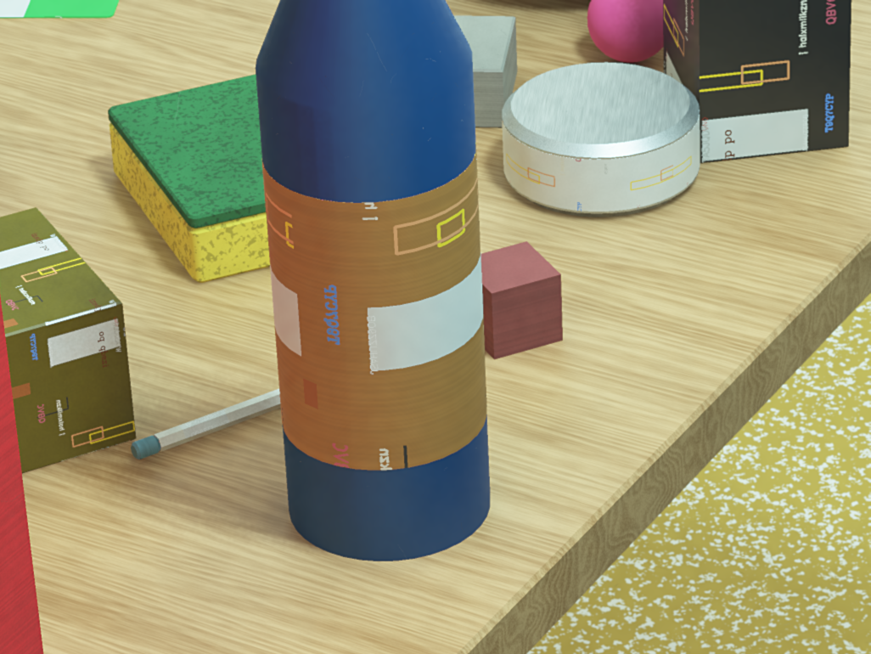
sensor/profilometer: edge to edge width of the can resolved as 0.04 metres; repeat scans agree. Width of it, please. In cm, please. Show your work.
Actual size ≈ 4.0 cm, as given
Answer: 4.0 cm
